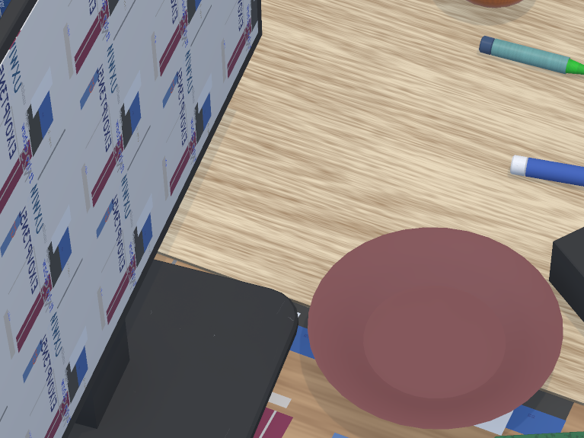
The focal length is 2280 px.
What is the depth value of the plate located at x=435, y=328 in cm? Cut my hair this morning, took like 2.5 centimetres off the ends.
144.3
